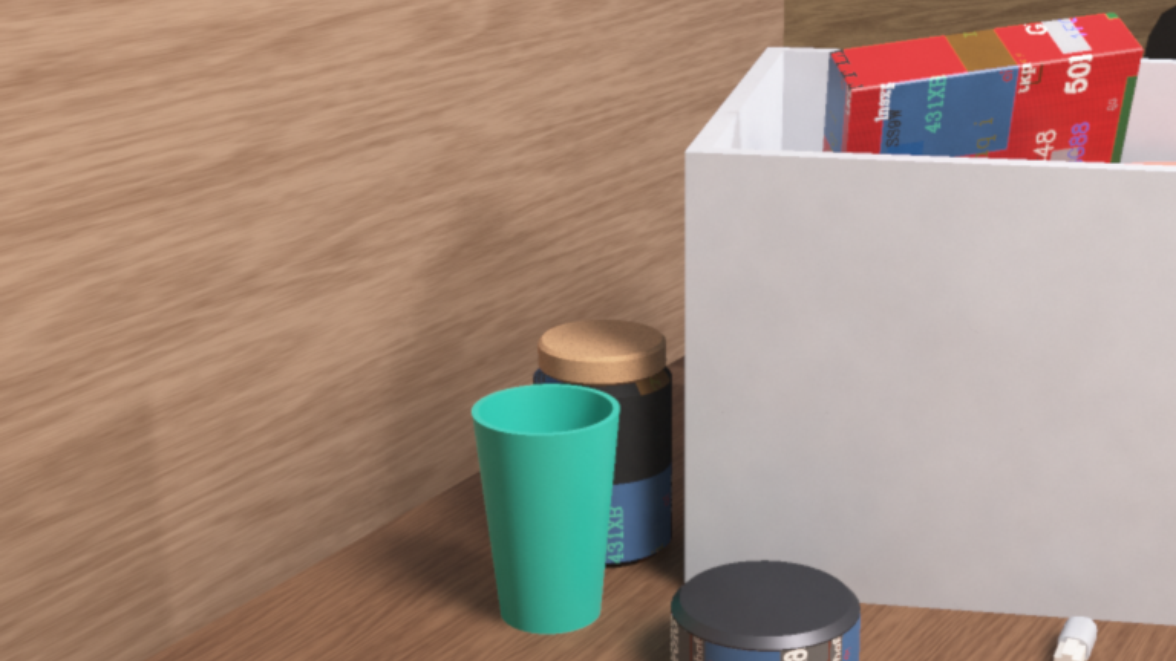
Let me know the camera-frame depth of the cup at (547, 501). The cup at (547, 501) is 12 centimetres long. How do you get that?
True size = 12.0 cm (your figure)
Edges: (545, 384), (545, 632)
Size in the image = 632 - 384 = 248 px
Focal length ≈ 1850 px
Depth = focal length * true size / size in the image = 1850 * 12.0 / 248 = 89.5 cm
